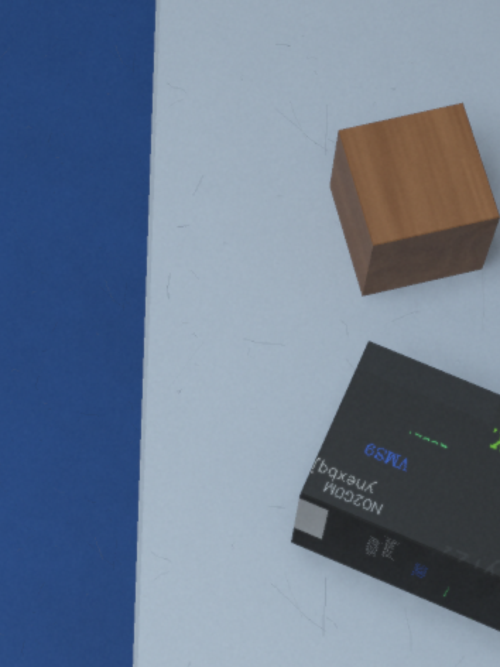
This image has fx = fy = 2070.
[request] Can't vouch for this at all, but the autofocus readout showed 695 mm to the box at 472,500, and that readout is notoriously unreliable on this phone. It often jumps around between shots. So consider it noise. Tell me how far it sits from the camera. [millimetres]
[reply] 788
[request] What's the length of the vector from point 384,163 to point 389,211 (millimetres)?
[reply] 22
